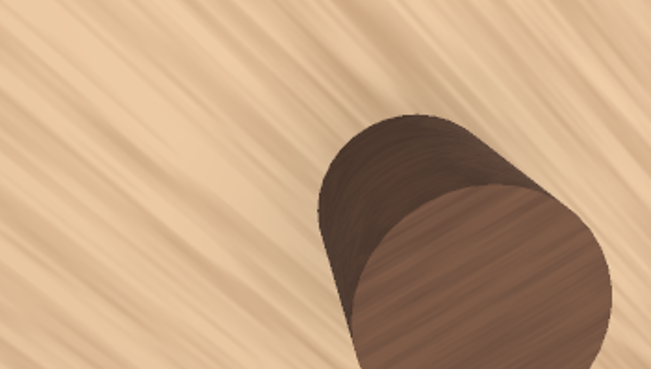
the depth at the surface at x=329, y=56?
9 inches.
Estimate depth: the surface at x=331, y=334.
10 inches.
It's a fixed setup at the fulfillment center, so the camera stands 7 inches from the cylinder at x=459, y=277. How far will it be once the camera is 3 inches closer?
4 inches.
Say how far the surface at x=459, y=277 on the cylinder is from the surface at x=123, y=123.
4 inches.
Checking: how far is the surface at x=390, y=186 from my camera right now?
8 inches.
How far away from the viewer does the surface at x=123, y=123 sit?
10 inches.
